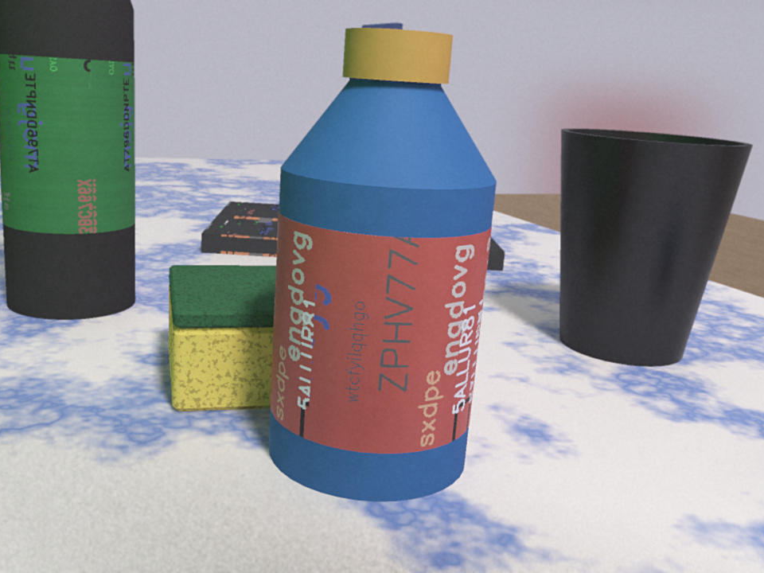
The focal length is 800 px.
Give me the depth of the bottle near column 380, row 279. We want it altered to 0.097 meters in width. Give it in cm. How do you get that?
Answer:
Actual size ≈ 5.9 cm
Opposite edges: (276, 259), (486, 270)
Size in pixels = √((486 − 276)² + (270 − 259)²) = 210 px
Distance from the camera = focal length × actual size ÷ size in pixels = 800 × 5.9 ÷ 210 = 22.5 cm
